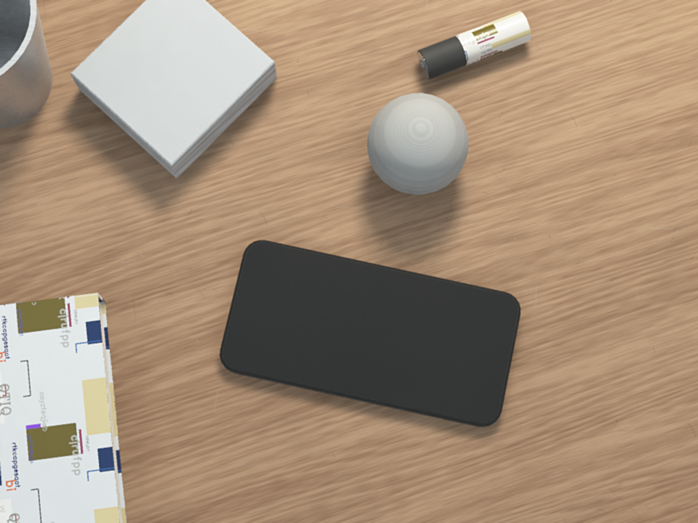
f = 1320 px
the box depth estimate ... 74.8 centimetres
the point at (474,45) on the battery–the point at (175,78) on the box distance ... 17.3 centimetres
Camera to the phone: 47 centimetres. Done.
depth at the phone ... 47 centimetres
